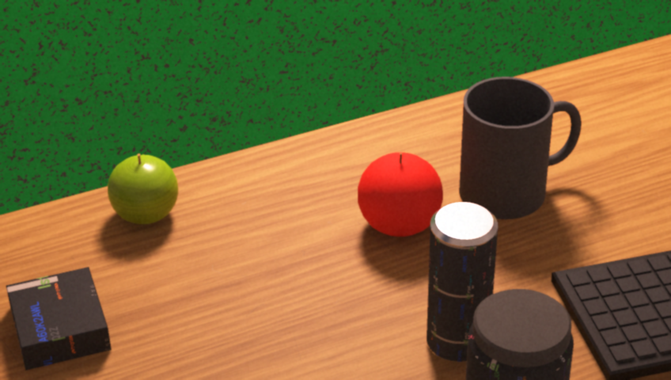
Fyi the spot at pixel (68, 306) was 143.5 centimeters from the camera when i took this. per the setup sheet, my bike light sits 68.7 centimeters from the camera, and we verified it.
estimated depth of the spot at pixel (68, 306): 143.5 centimeters
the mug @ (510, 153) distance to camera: 152.7 centimeters
